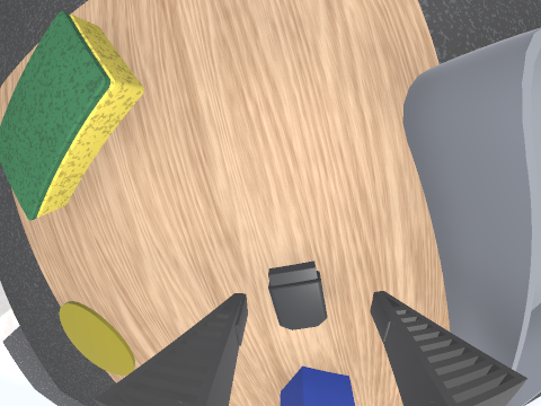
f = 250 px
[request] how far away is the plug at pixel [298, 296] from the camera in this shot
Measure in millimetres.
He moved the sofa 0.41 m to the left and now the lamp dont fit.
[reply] About 124 millimetres
